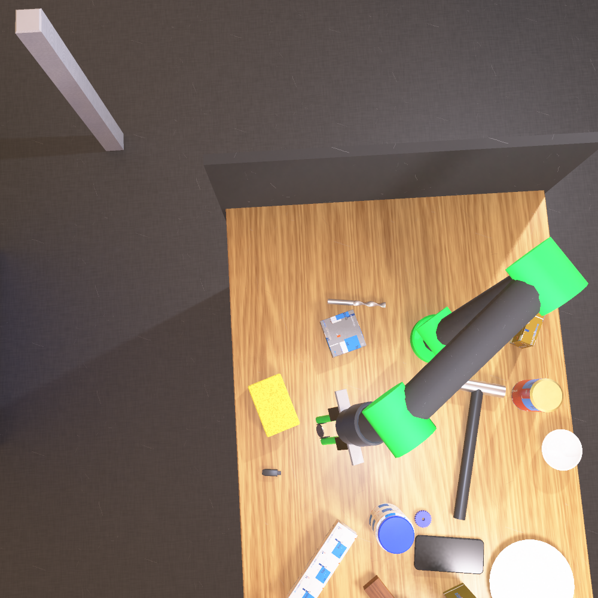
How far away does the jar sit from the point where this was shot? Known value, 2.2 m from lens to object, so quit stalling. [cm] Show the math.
Distance from the camera ≈ 220.0 cm (given)
So the depth is 220.0 cm.
